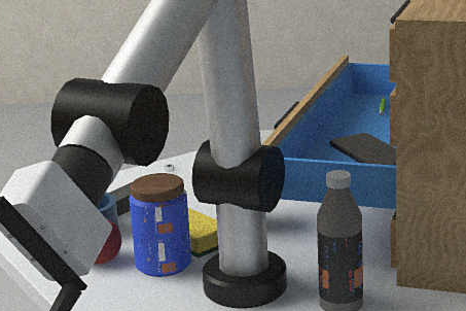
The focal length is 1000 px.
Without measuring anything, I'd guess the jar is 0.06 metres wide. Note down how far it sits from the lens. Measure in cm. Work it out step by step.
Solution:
Real span ~ 7.7 cm
Endpoints: (132, 227), (188, 222)
Span in the image = sqrt((188 - 132)**2 + (227 - 222)**2) = 56 px
Depth = focal length * real span / span in the image = 1000 * 7.7 / 56 = 137.5 cm
